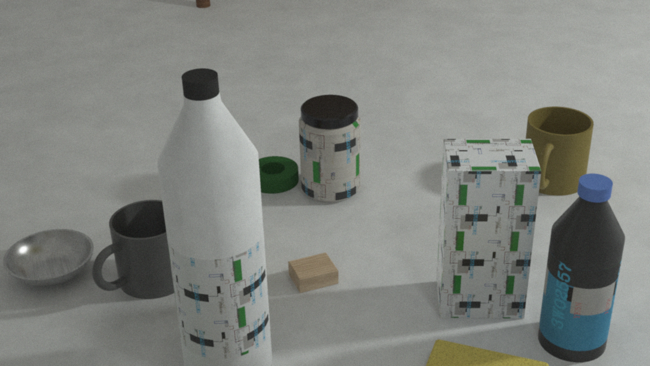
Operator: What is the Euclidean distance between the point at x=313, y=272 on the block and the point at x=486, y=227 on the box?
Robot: Somewhere around 0.209 m.
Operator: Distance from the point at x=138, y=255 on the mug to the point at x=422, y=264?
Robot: Approximately 0.321 m.
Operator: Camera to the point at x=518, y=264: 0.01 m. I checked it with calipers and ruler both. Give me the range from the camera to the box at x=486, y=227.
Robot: Somewhere near 0.901 m.
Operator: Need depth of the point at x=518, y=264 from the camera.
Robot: About 0.922 m, going by the photo. Is 0.01 m a typo?
